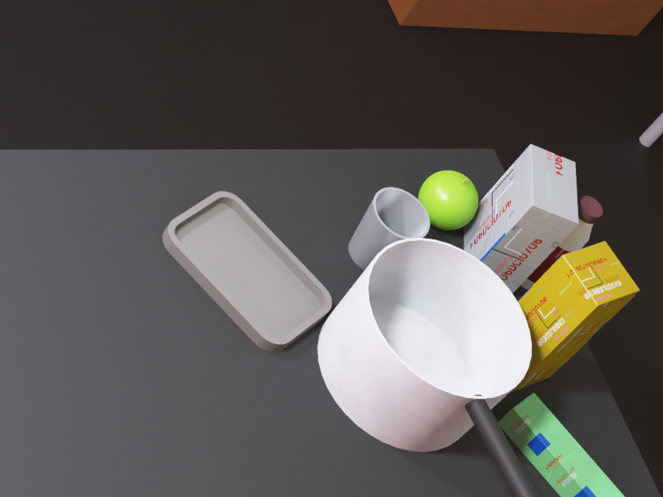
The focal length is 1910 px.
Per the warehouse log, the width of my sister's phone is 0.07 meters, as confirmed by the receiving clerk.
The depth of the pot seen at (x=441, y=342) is 2.13 meters.
